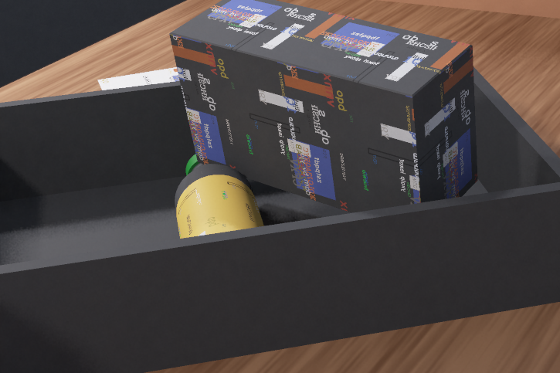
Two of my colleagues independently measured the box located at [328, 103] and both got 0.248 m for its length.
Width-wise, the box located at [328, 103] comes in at 0.147 m.
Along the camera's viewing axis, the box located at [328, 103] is 0.826 m out.
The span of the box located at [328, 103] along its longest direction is 0.248 m.
